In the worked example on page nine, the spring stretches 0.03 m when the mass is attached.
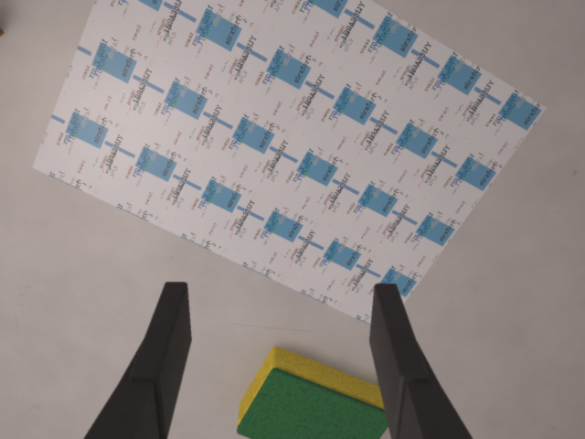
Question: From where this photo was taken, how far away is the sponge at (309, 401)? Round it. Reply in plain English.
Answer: Around 0.43 m.

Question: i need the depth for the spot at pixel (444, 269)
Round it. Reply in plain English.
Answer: It's roughly 0.43 m from the lens.

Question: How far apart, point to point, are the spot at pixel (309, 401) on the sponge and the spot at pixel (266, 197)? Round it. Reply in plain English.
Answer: ~0.17 m

